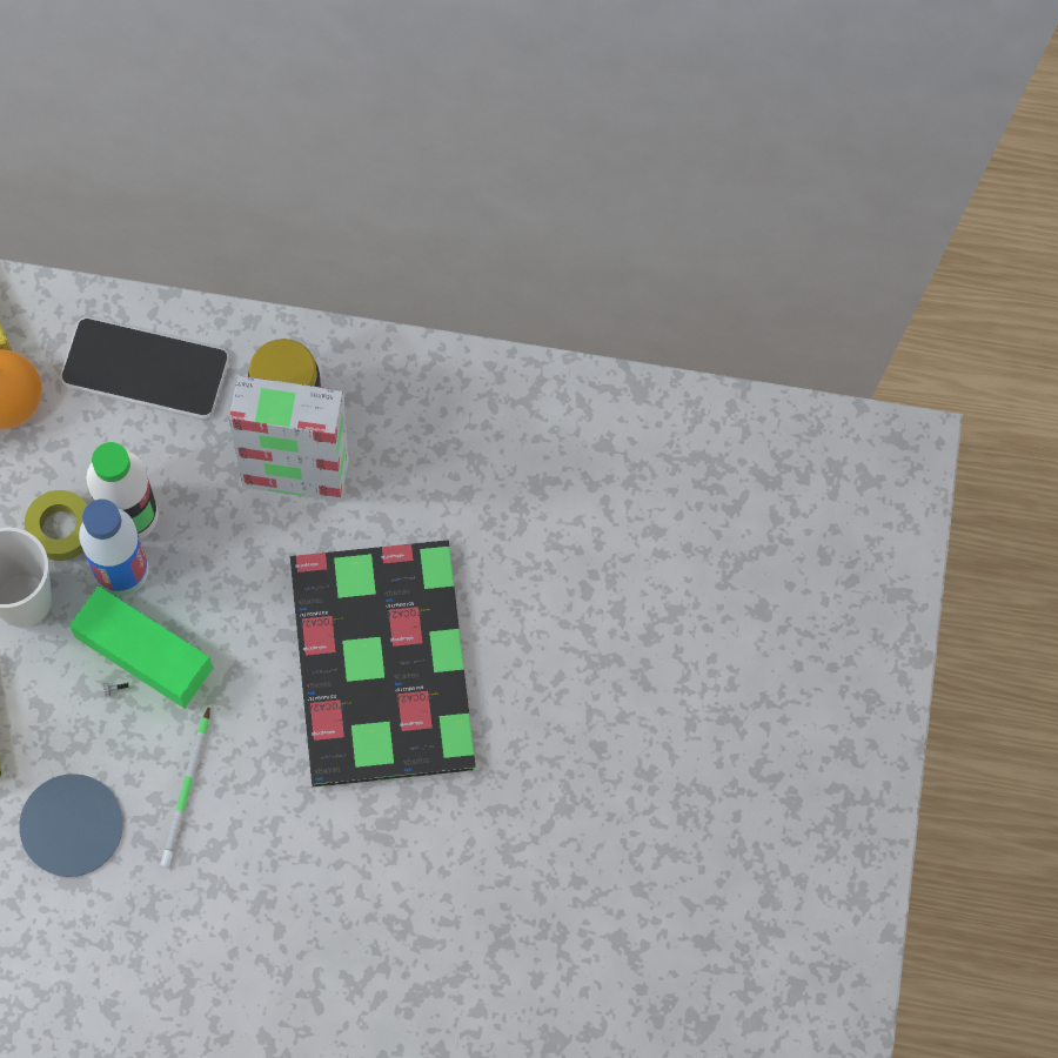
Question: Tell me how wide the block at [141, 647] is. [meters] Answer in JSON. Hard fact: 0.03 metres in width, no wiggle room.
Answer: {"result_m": 0.03}

